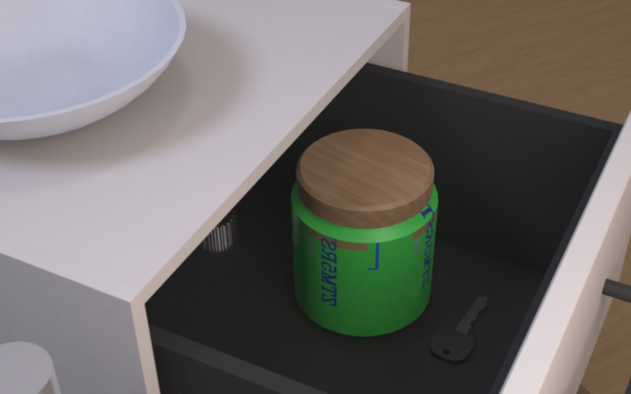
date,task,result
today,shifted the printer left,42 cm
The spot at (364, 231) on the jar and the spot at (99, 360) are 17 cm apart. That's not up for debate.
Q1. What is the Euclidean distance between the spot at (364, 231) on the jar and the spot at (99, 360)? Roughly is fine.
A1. 17 cm

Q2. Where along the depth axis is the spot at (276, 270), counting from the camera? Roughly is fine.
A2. 62 cm

